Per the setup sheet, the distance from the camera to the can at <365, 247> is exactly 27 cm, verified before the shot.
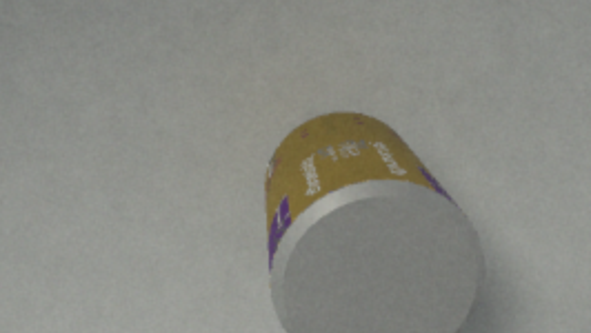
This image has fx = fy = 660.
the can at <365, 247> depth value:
27 cm.
